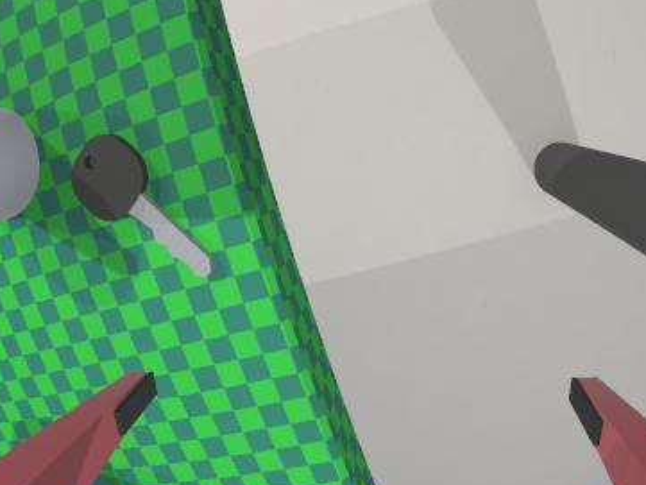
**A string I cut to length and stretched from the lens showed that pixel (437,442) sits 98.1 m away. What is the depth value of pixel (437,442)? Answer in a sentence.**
I think there's been a mix-up: it looks like 98.1cm, not 98.1 m.

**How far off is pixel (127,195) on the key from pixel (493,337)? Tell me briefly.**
Around 85.8cm.

